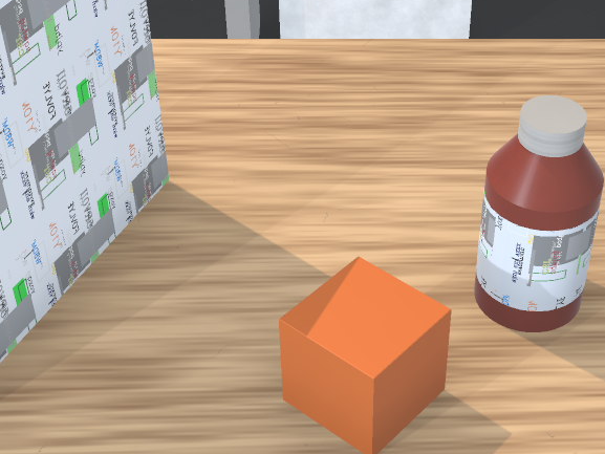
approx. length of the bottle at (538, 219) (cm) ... 12
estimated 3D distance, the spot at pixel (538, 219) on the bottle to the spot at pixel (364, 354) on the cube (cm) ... 10.5
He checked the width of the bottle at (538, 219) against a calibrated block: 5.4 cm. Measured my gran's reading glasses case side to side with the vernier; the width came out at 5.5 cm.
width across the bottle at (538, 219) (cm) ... 5.4
